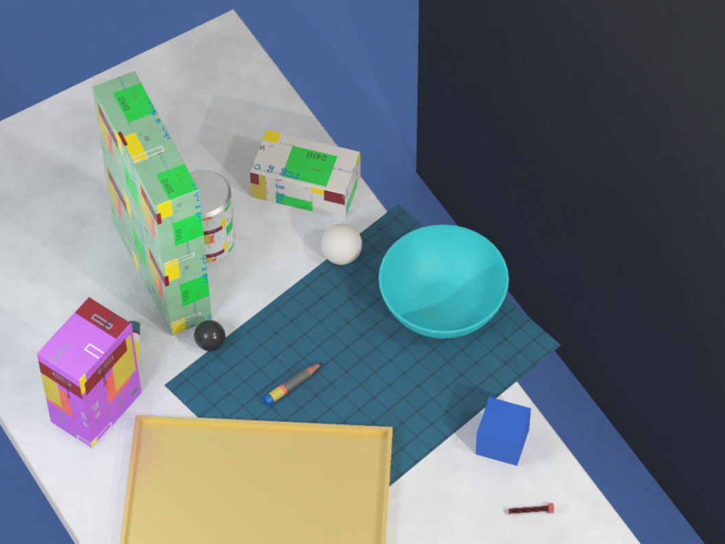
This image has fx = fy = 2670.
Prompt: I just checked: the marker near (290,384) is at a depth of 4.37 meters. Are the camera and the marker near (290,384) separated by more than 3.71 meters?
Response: yes

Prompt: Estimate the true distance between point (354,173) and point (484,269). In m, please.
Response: approximately 0.29 meters

